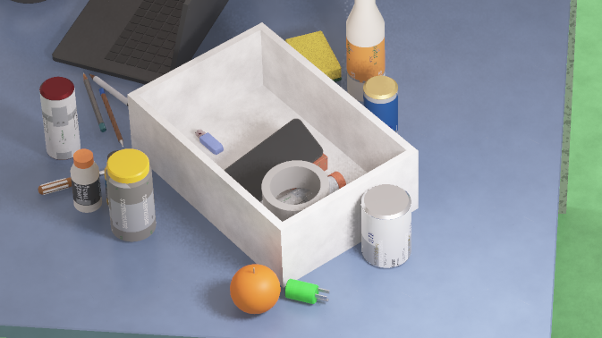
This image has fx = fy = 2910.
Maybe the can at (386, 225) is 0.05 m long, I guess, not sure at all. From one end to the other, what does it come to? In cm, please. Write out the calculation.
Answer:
Depth ≈ 429.3 cm
Endpoints: (386, 184), (386, 267)
Size in pixels = 267 - 184 = 83 px
Real size = depth × size in pixels / focal length = 429.3 × 83 / 2910 = 12.2 cm
